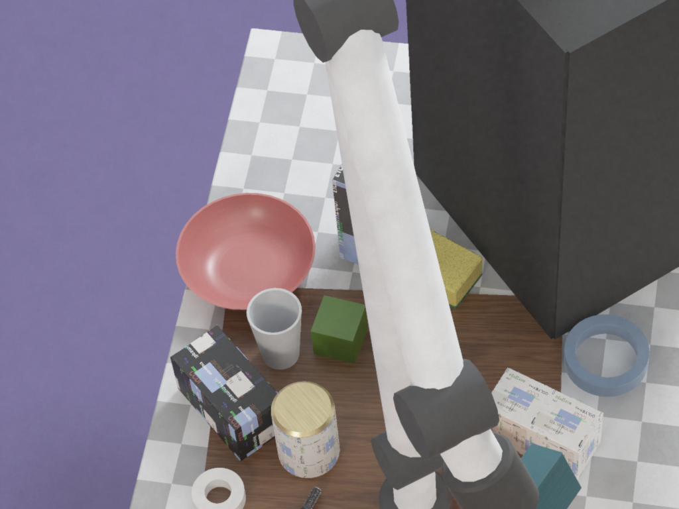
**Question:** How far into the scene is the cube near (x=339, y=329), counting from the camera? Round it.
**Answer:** 8 feet

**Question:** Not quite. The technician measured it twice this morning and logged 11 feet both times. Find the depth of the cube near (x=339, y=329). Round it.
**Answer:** 11 feet

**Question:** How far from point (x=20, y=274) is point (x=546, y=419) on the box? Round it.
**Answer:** 6 feet

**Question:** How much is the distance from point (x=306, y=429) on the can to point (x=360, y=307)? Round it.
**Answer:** 1 foot

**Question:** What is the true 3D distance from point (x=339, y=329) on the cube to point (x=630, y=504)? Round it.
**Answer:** 2 feet

